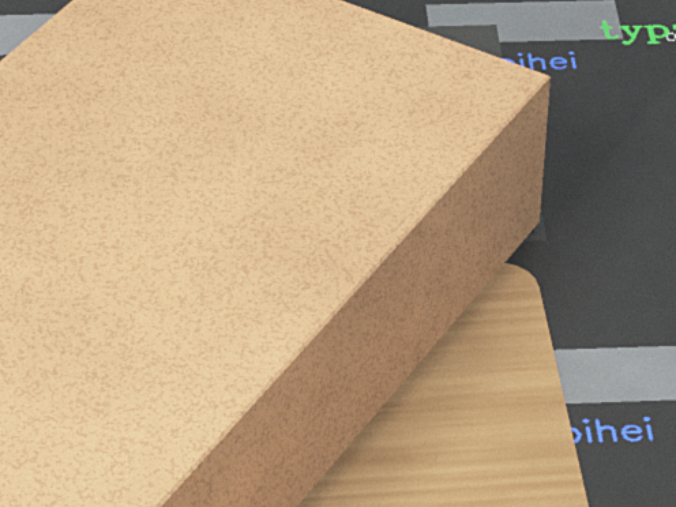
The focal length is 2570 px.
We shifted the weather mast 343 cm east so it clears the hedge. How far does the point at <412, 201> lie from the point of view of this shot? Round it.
72 cm
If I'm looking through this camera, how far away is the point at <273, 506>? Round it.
70 cm
